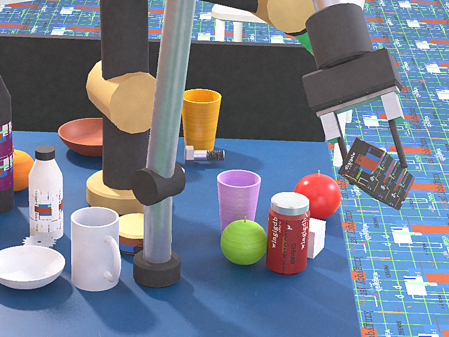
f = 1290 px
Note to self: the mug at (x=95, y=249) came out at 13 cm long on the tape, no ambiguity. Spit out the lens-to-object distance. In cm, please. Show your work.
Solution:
Real size = 13.0 cm (from the question)
Edges: (95, 206), (96, 290)
Size in pixels = √((96 - 95)² + (290 - 206)²) = 84 px
Depth = focal length · real size / size in pixels = 1290 · 13.0 / 84 = 199.6 cm
